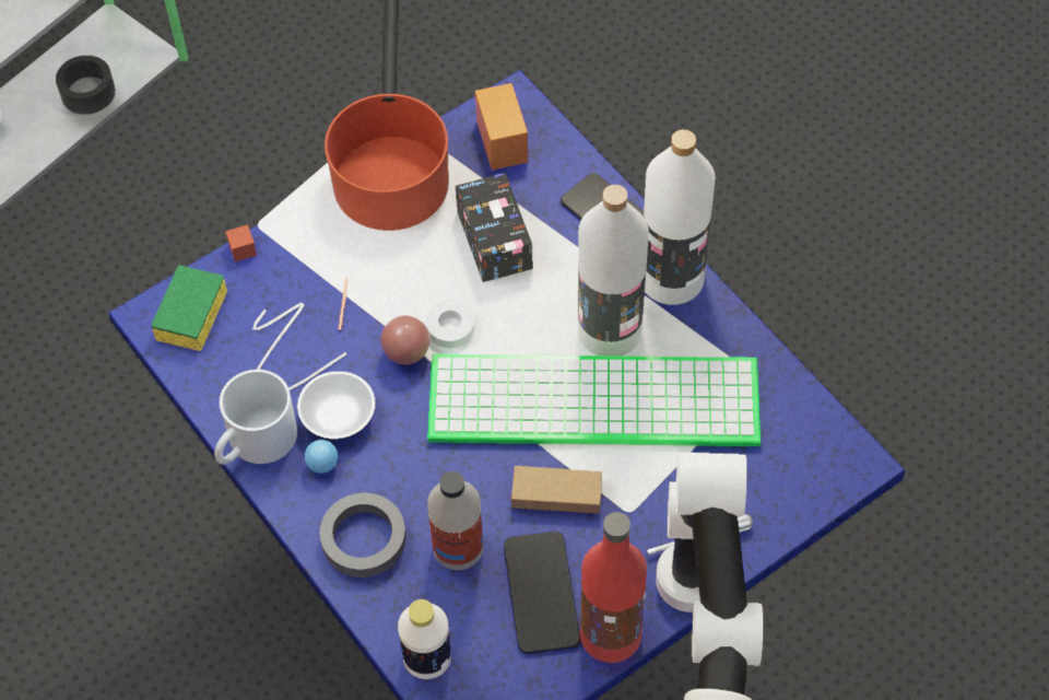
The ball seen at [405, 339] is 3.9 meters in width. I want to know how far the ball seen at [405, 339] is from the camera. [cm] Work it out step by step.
3.9 meters can't be right, so I'll go by the picture.
Physical size ≈ 6.5 cm
Opposite edges: (380, 339), (429, 339)
Apparent size = 429 - 380 = 49 px
Focal length ≈ 2060 px
Depth = focal length × physical size / apparent size = 2060 × 6.5 / 49 = 273.3 cm
